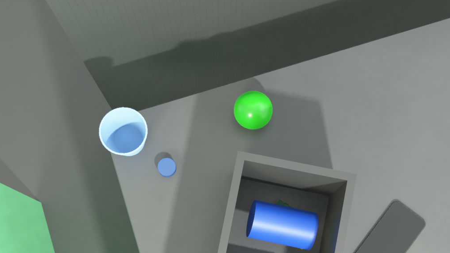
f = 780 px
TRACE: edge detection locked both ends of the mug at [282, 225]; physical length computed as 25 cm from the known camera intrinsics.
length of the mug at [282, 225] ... 25 cm
